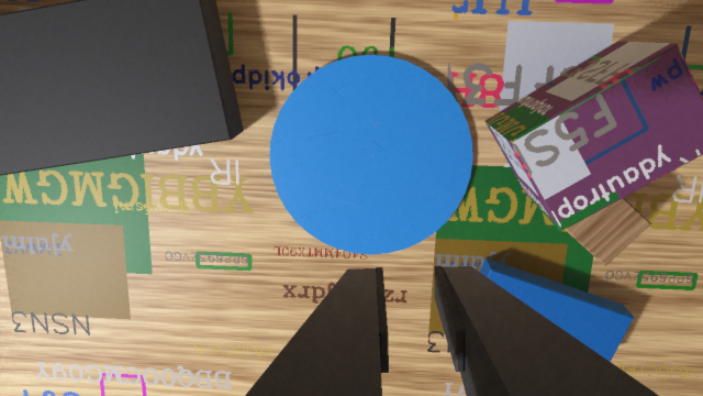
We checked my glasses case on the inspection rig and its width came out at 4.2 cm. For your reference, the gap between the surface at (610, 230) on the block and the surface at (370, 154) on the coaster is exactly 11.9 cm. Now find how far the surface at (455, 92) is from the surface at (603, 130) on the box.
roughly 7.8 cm
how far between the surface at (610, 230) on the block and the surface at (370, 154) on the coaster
11.9 cm
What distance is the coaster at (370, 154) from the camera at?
roughly 29 cm
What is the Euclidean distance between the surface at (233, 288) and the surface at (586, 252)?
roughly 19 cm
